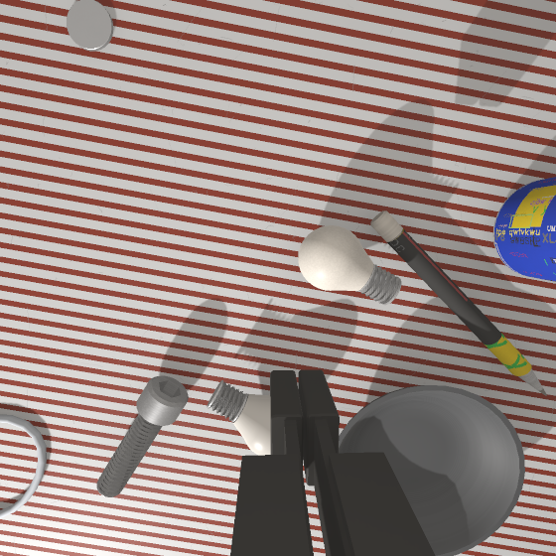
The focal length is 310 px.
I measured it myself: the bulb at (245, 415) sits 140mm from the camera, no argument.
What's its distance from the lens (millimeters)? 140
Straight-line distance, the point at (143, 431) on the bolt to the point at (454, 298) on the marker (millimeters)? 159
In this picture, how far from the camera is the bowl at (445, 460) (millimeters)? 163
